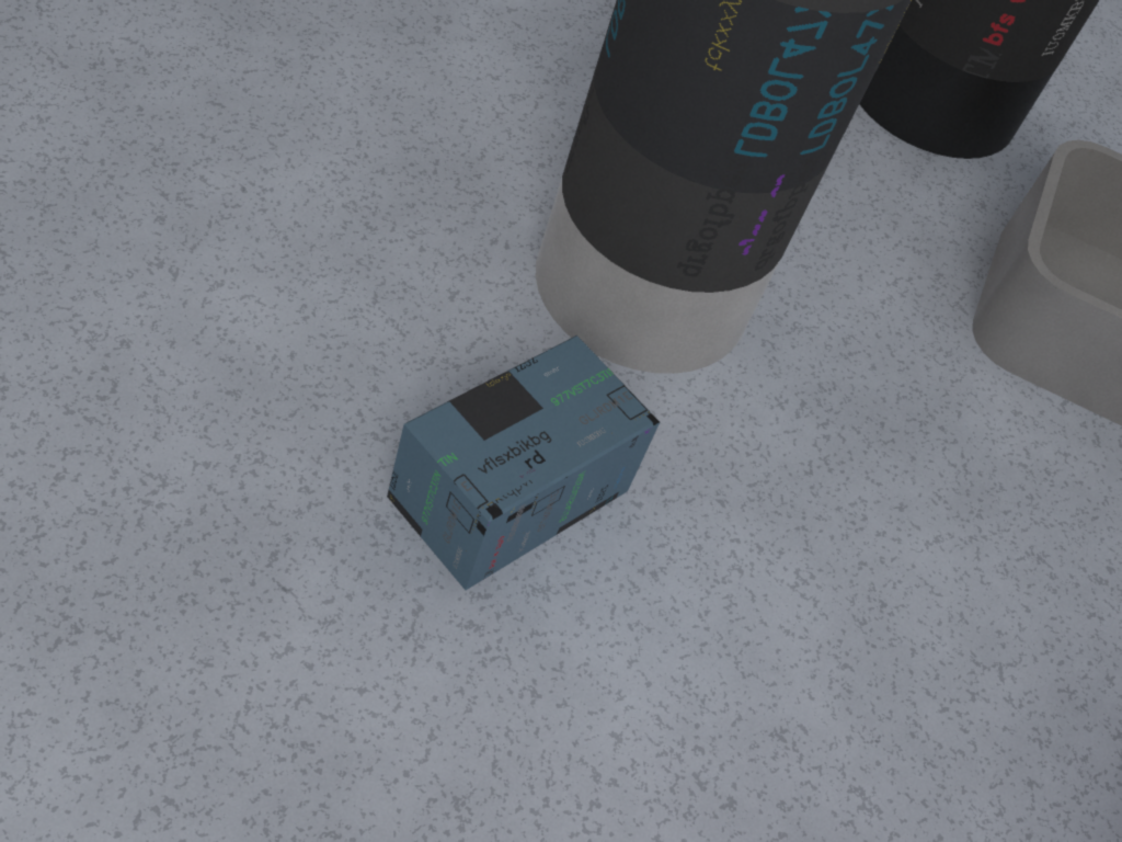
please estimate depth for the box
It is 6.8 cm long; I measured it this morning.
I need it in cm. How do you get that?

Physical size ≈ 6.8 cm (your figure)
Edges: (409, 522), (627, 389)
Size in pixels = √((627 − 409)² + (522 − 389)²) = 255 px
Focal length ≈ 1400 px
Depth = focal length × physical size / size in pixels = 1400 × 6.8 / 255 = 37.3 cm
